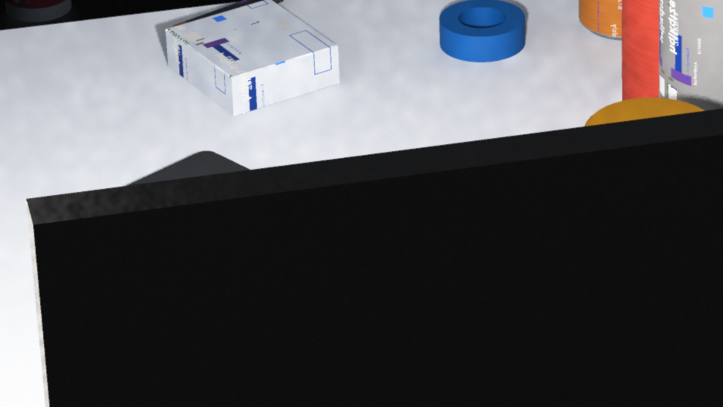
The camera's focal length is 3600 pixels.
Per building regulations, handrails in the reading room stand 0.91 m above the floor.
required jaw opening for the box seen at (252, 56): 0.1 m
